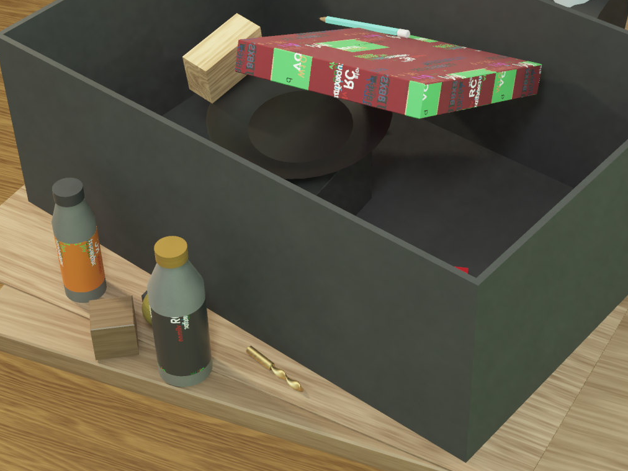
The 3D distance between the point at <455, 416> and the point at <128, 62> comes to 0.604 m.
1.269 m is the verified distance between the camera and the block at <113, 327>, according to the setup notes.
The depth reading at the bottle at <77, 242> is 1.302 m.
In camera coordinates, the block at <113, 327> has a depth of 1.269 m.
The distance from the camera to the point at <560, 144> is 1.439 m.
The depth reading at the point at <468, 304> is 1.075 m.
